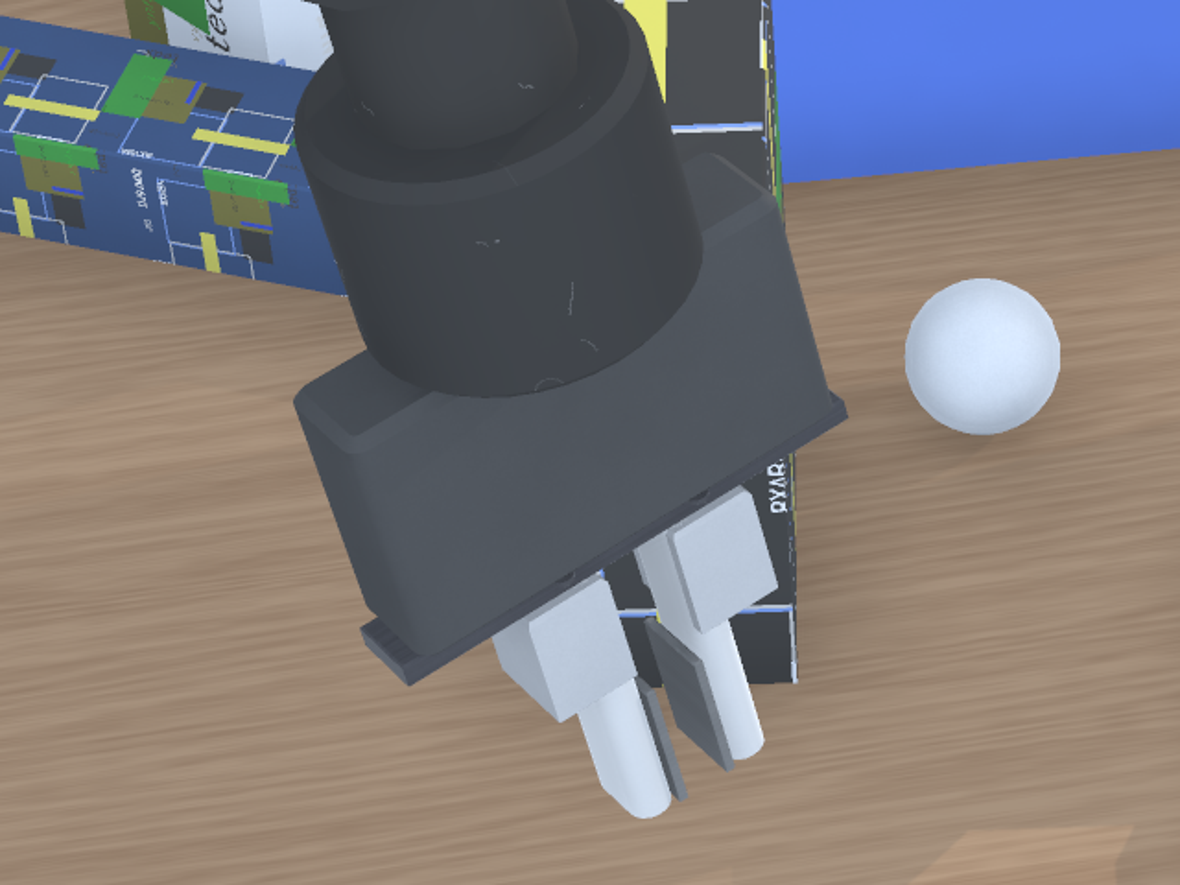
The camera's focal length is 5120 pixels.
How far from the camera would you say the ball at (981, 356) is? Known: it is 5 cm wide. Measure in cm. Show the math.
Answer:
Actual size ≈ 5.0 cm (your figure)
Opposite edges: (906, 356), (1059, 356)
Apparent size = 1059 - 906 = 153 px
Depth = focal length · actual size / apparent size = 5120 · 5.0 / 153 = 167.3 cm
